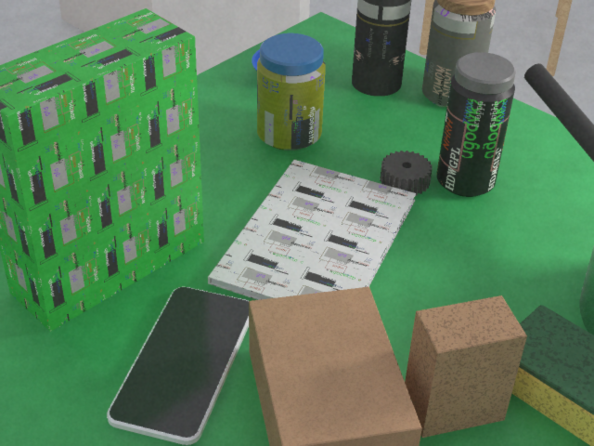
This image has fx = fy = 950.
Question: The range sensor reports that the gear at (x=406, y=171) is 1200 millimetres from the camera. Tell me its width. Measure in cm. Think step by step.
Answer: Distance: about 120.0 cm (from the question)
Endpoints: (381, 162), (430, 178)
Size in the image = sqrt((430 - 381)^2 + (178 - 162)^2) = 52 px
Real size = distance * size in the image / focal length = 120.0 * 52 / 950 = 6.6 cm
